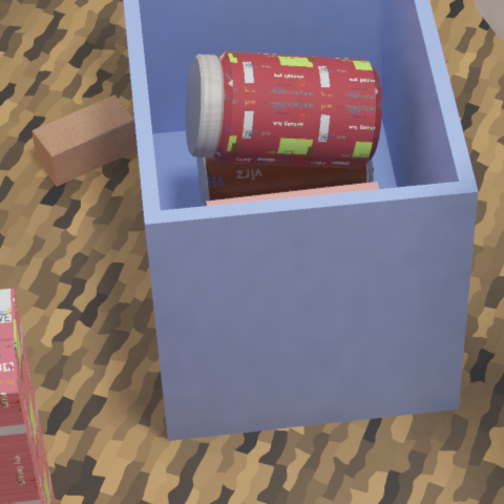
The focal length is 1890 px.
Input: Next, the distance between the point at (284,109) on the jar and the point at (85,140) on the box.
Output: About 24 cm.
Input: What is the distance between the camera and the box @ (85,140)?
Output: About 142 cm.
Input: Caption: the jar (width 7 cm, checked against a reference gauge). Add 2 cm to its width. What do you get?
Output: 9 cm.
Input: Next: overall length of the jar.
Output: About 13 cm.
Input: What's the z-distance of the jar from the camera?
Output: About 118 cm.
